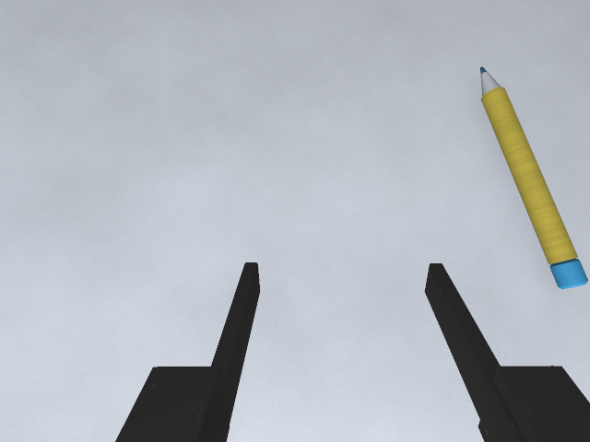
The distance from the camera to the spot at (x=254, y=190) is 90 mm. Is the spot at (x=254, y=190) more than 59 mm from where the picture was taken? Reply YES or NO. YES
